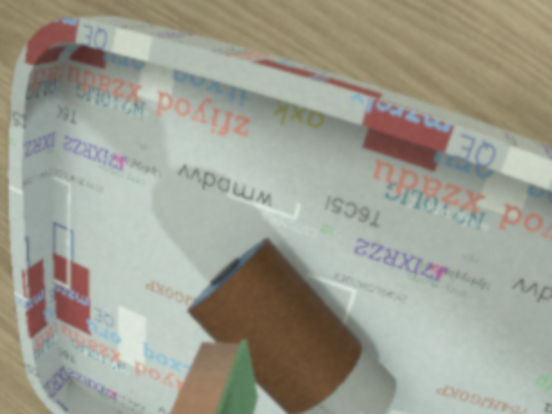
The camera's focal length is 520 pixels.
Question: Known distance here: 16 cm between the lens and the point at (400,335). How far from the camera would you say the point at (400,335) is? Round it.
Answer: 16 cm

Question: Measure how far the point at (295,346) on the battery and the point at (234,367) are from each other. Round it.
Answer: approximately 4 cm

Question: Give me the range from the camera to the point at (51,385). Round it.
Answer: approximately 21 cm

